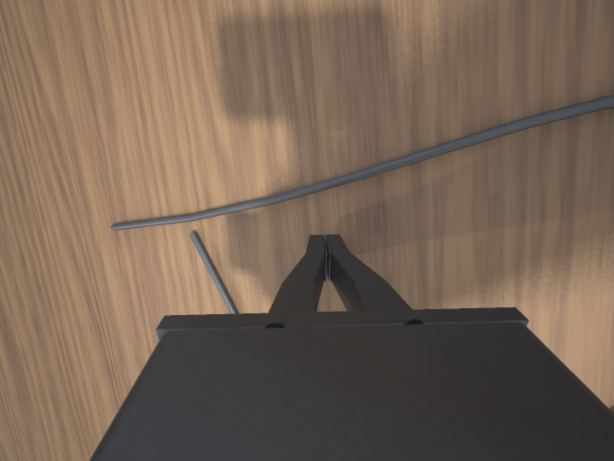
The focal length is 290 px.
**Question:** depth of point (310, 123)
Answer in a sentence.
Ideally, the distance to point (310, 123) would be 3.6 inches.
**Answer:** The range from the camera to point (310, 123) is 5 inches.

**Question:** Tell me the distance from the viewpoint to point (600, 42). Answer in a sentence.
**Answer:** The depth at point (600, 42) is 3.7 inches.

